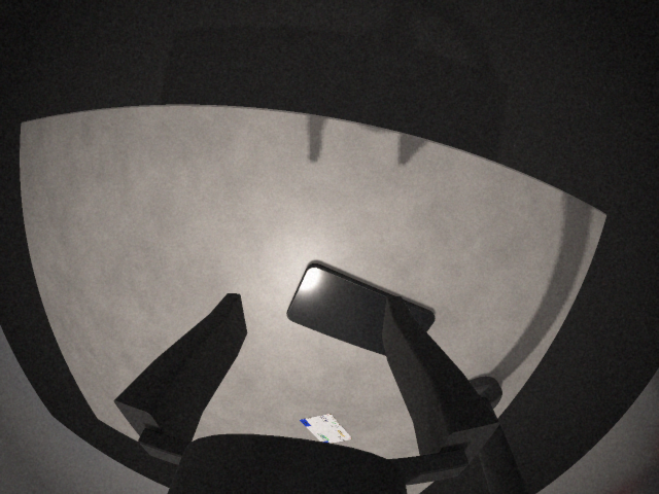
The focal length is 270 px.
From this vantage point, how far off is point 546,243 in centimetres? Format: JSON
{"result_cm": 24.8}
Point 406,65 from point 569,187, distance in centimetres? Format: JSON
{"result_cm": 89.8}
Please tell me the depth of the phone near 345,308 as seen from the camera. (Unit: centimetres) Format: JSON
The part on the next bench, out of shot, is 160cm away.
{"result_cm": 27.7}
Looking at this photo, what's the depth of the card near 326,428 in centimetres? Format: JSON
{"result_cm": 36.5}
